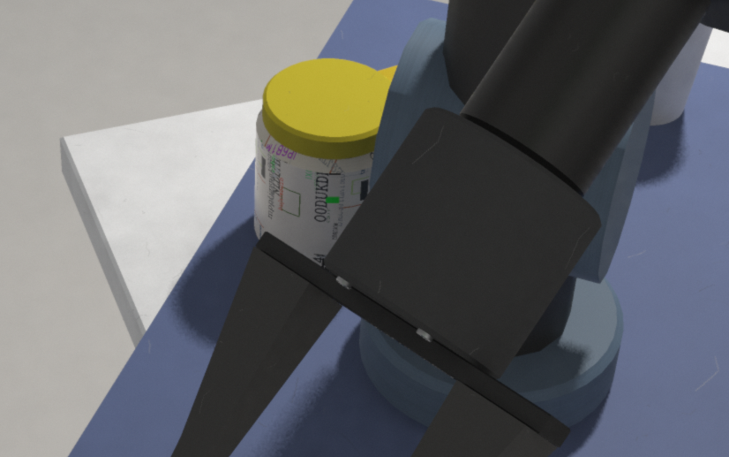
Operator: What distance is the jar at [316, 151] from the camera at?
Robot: That's 95.3 cm.
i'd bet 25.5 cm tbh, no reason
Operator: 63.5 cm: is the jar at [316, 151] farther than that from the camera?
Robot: Yep.
